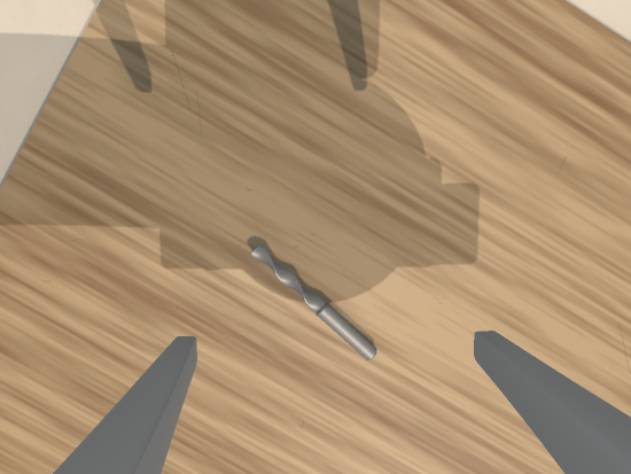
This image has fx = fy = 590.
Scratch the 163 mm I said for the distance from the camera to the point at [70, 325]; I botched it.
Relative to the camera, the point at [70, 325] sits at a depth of 227 mm.
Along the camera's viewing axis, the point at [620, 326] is 238 mm out.
